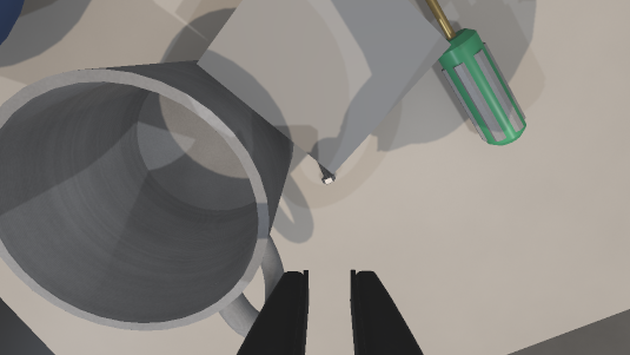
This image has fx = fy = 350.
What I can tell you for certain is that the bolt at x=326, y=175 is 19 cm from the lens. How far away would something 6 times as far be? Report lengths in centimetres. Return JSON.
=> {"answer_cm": 114}
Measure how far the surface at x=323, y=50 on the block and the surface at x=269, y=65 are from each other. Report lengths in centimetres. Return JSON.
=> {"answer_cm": 1.9}
